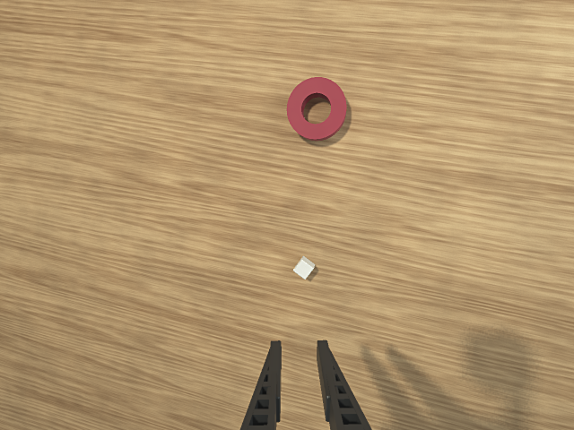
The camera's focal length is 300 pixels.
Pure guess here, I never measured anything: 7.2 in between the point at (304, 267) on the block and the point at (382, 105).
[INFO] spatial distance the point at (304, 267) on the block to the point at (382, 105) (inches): 7.9
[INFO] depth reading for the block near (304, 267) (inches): 13.6
